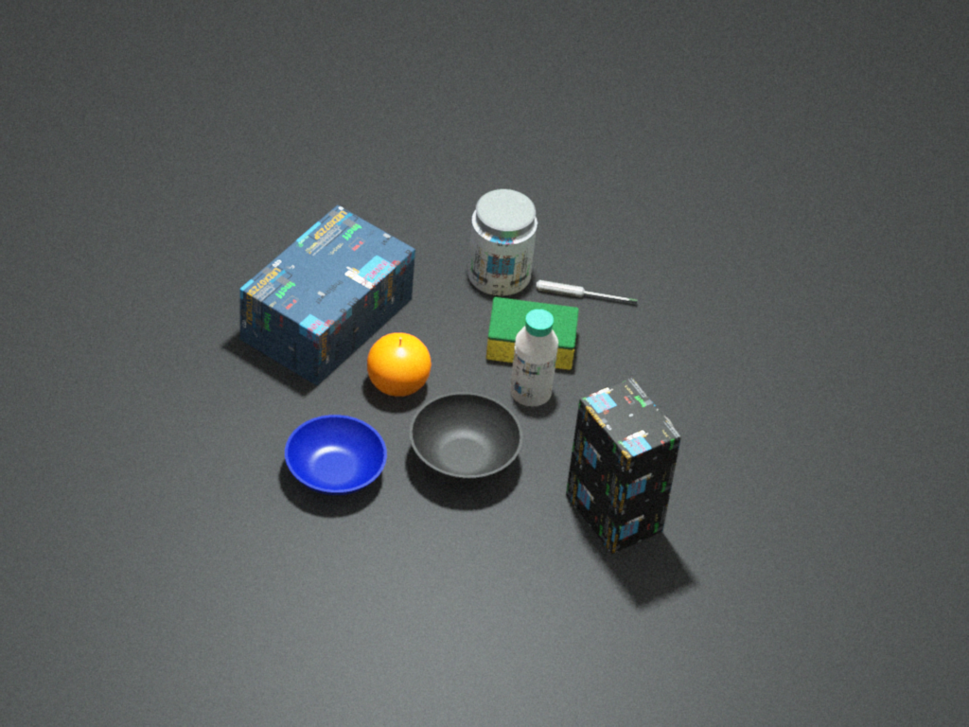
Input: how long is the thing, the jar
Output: I'd say 0.13 m.
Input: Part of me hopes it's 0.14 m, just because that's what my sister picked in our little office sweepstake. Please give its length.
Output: 0.13 m or so.
